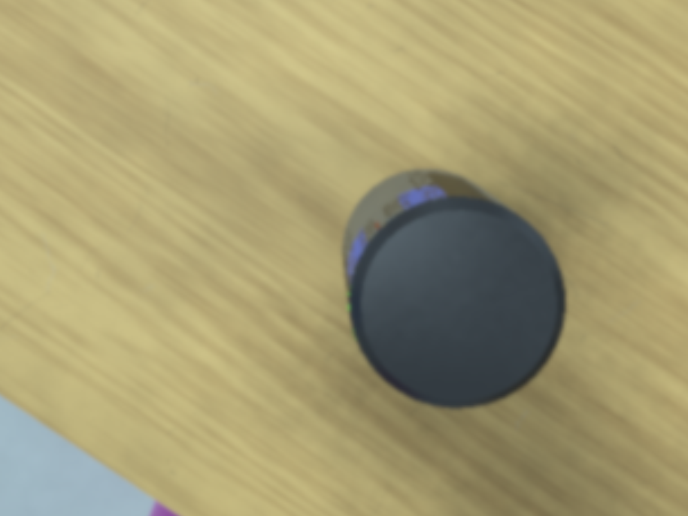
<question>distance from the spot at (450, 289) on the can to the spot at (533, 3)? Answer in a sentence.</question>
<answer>The direct distance between the spot at (450, 289) on the can and the spot at (533, 3) works out to 0.159 metres.</answer>
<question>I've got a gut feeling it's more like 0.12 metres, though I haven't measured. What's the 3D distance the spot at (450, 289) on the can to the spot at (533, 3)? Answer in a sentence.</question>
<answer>As the crow flies, the spot at (450, 289) on the can to the spot at (533, 3) is 0.159 metres.</answer>
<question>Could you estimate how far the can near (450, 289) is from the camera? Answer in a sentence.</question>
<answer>The camera sees the can near (450, 289) at a depth of 0.351 metres.</answer>
